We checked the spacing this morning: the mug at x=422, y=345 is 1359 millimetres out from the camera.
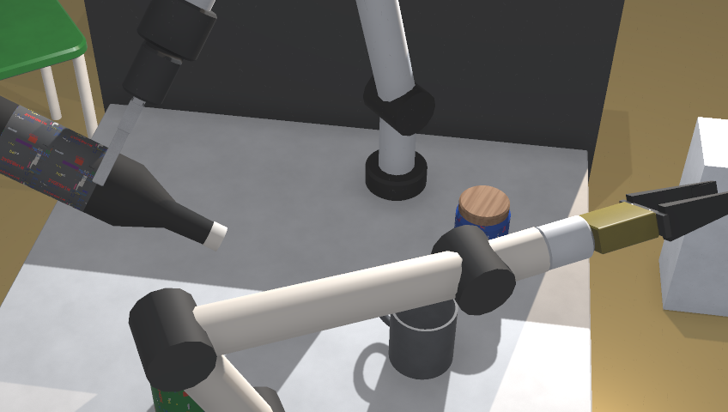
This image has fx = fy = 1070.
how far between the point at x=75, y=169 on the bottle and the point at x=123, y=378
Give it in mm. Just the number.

296

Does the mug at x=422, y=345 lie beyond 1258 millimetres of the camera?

yes

